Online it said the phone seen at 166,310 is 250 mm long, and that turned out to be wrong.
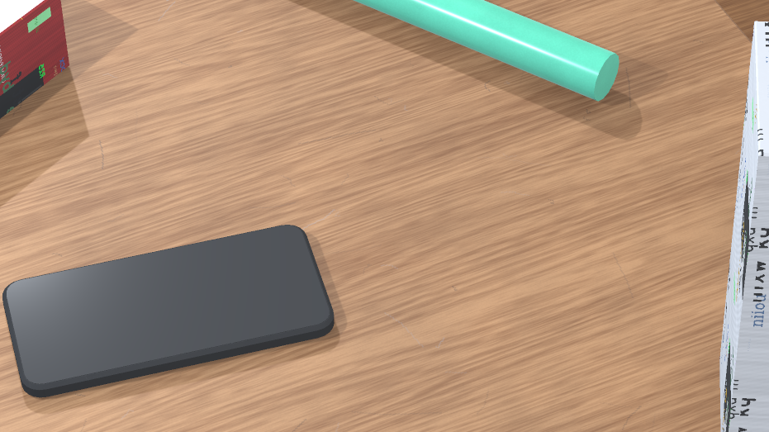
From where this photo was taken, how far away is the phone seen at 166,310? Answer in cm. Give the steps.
Actual size ≈ 14.0 cm
Edges: (12, 342), (320, 276)
Apparent size = sqrt((320 - 12)^2 + (342 - 276)^2) = 315 px
Focal length ≈ 2610 px
Depth = focal length * actual size / apparent size = 2610 * 14.0 / 315 = 116.0 cm
